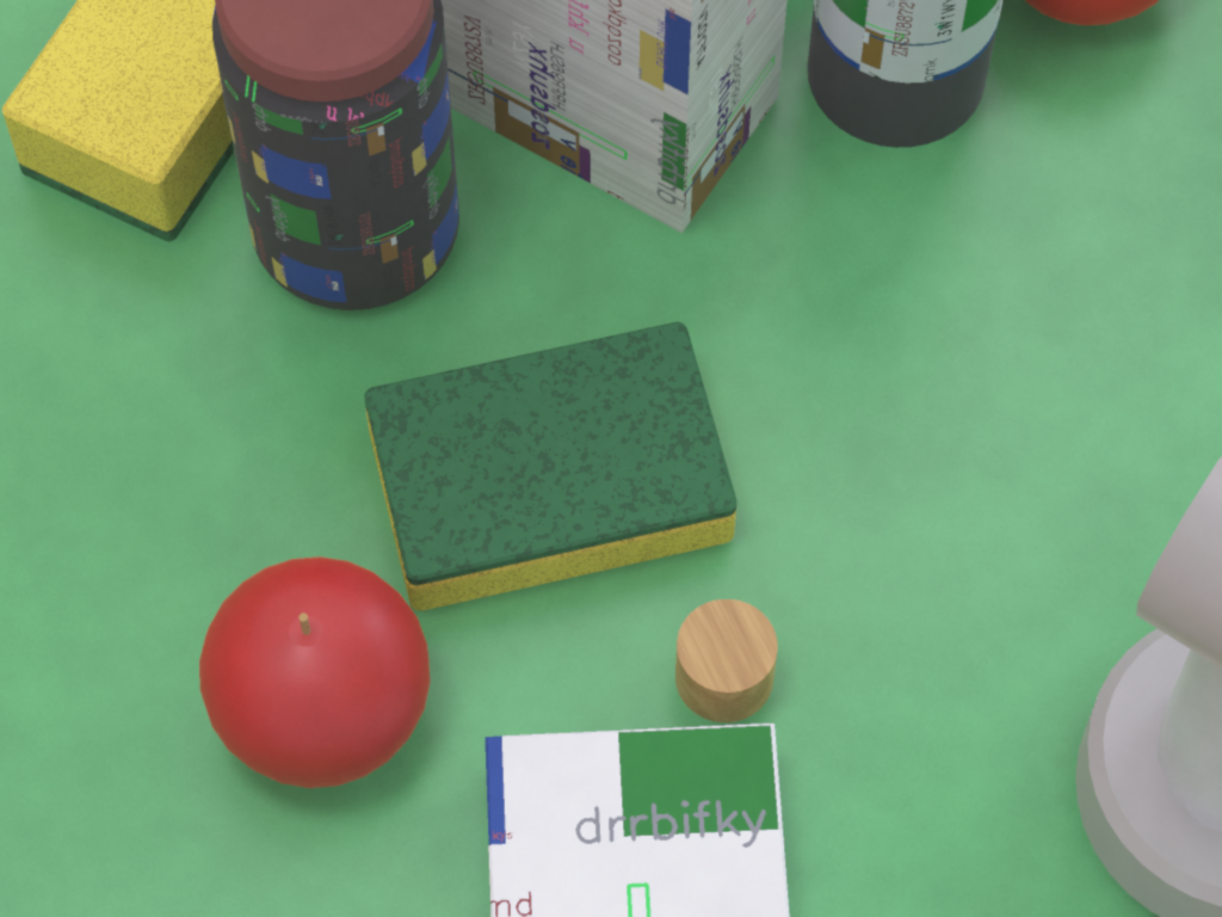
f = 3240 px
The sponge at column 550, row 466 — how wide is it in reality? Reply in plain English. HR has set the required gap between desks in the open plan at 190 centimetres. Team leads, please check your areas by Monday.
The sponge at column 550, row 466: about 7.1 centimetres.
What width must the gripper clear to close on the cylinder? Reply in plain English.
That'd be about 3 centimetres.
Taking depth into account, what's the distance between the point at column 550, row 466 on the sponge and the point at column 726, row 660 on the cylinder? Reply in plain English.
Just about 8.3 centimetres.
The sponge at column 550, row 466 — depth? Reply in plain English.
The depth is 99 centimetres.
